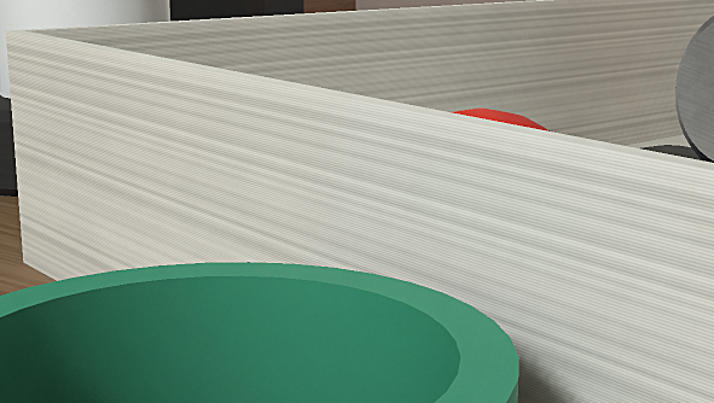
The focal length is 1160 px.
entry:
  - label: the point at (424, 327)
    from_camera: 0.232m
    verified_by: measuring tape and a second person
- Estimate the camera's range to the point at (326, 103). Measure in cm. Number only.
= 29.4
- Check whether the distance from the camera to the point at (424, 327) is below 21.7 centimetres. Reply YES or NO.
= NO.
